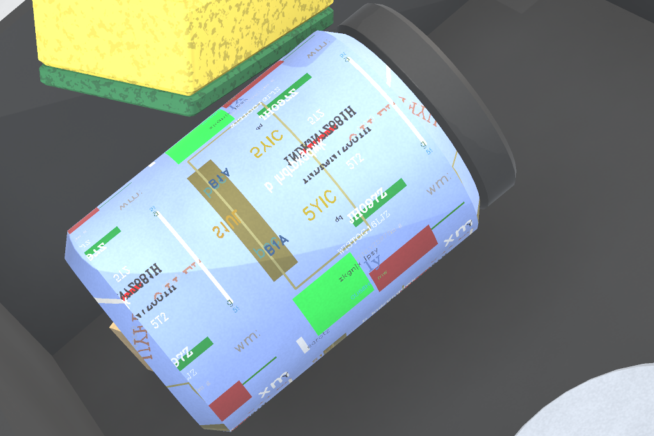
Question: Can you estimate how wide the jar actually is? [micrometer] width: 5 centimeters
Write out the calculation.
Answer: Physical size = 5.0 cm (your figure)
No estimate is needed, so the answer is 5.0 cm.
